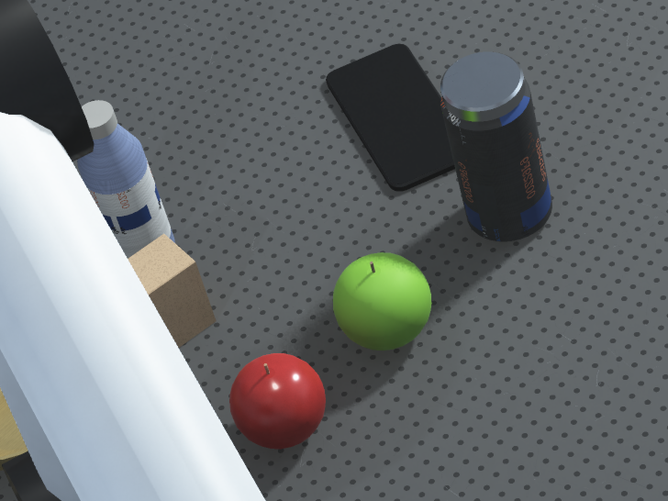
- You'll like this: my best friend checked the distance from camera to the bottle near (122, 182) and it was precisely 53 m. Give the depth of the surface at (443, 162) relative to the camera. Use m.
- 2.17 m
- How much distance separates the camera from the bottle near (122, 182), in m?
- Roughly 2.09 m. The 53 m figure must have the wrong number or unit.
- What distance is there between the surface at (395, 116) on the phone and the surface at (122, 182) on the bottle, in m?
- 0.26 m
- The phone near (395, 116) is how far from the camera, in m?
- 2.22 m
